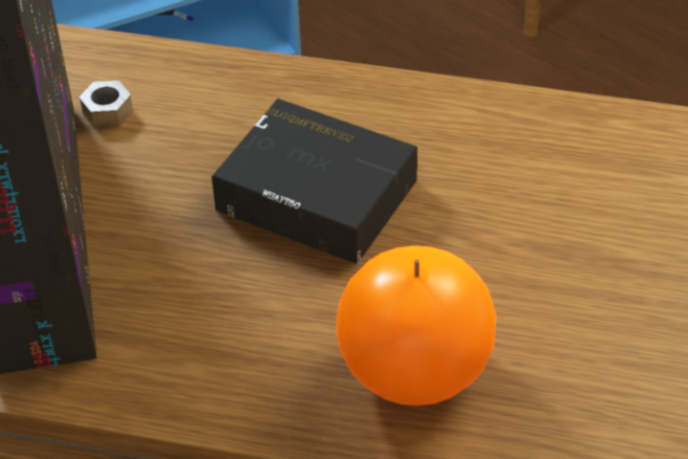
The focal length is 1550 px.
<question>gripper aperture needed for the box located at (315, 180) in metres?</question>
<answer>Around 0.094m.</answer>
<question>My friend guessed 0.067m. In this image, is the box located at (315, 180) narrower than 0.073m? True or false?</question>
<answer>False.</answer>
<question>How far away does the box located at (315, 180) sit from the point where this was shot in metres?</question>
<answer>Around 0.83m.</answer>
